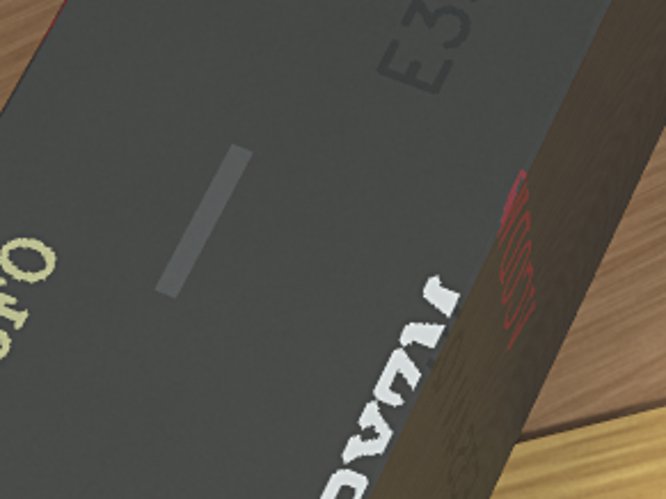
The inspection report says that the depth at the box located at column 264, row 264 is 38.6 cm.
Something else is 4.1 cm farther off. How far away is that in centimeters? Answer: 42.7 cm
